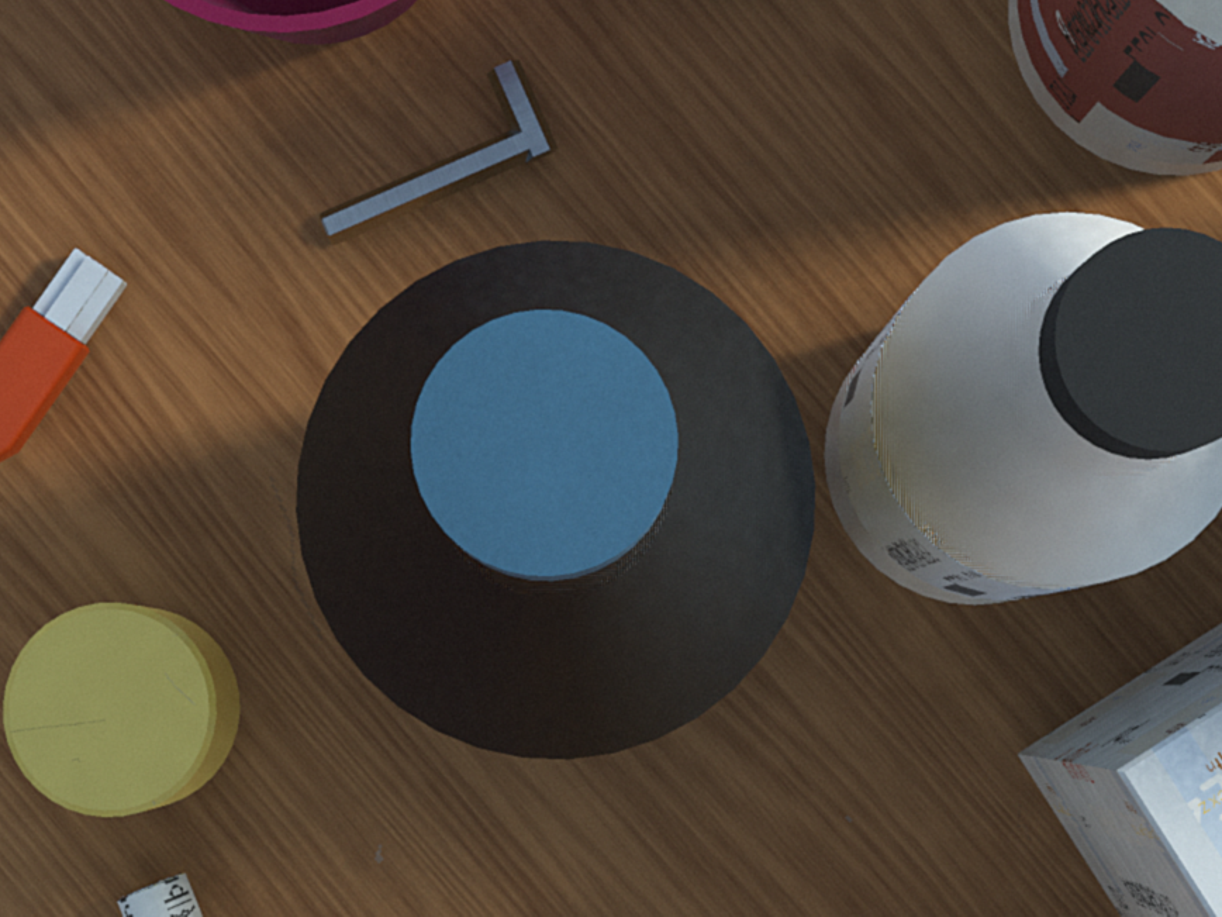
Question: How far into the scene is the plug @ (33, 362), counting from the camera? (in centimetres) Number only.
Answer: 67.2

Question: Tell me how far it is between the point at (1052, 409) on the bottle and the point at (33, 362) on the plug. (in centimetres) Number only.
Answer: 26.5

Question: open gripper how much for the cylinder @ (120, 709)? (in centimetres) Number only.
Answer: 4.7

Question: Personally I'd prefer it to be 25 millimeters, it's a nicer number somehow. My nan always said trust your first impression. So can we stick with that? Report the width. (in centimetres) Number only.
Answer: 4.7

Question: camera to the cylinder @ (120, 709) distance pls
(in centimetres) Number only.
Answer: 63.3

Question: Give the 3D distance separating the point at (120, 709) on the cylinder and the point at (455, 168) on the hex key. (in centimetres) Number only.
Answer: 13

